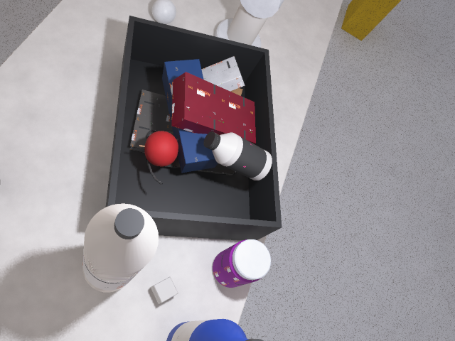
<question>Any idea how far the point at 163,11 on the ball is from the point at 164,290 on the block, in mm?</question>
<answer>609</answer>
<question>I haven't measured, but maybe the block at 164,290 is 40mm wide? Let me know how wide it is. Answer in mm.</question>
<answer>37</answer>
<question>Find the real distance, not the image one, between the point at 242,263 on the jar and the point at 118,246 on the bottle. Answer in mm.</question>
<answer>264</answer>
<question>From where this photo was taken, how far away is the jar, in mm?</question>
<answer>619</answer>
